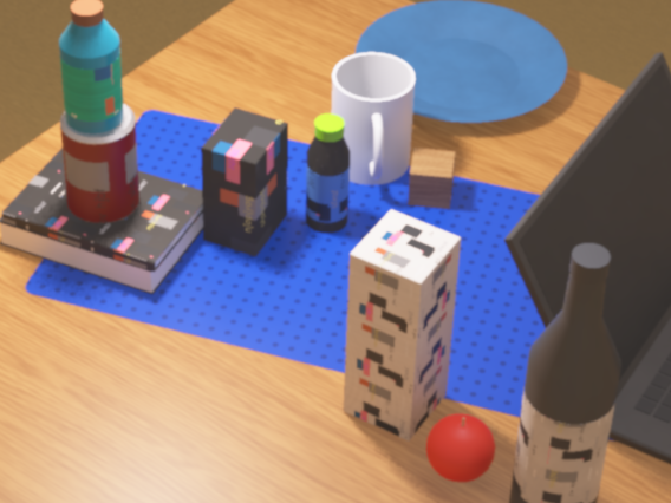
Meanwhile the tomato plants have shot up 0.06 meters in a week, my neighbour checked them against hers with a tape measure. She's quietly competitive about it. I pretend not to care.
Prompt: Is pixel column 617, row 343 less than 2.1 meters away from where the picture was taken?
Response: Yes.

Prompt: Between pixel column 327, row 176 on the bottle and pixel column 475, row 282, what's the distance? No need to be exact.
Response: 0.2 meters.

